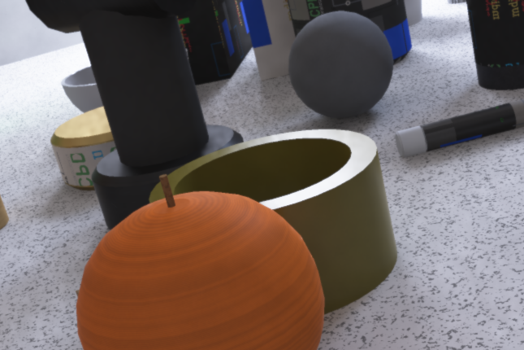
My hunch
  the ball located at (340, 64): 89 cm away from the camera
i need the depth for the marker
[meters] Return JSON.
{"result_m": 0.509}
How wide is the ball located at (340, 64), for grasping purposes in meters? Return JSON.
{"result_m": 0.065}
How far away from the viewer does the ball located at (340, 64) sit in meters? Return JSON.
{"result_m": 0.569}
